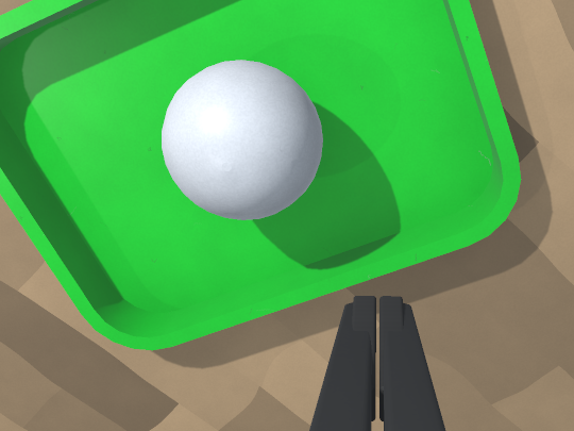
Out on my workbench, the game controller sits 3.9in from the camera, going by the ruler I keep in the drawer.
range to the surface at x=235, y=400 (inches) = 12.1
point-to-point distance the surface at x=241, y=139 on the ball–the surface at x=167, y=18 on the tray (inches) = 2.9
